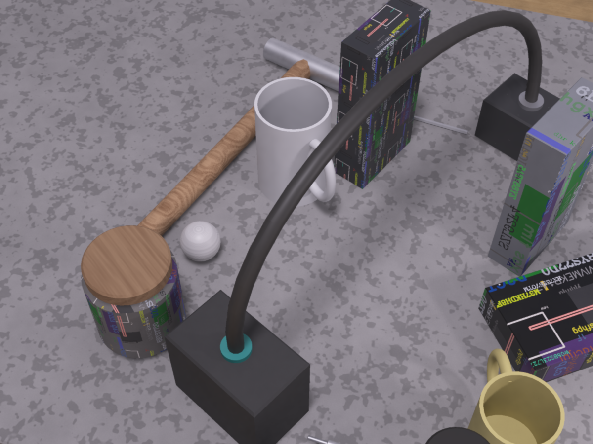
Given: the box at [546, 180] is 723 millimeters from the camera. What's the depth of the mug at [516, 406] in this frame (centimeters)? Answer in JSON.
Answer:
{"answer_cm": 71.9}
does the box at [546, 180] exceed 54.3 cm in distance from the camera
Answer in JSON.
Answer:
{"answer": true}
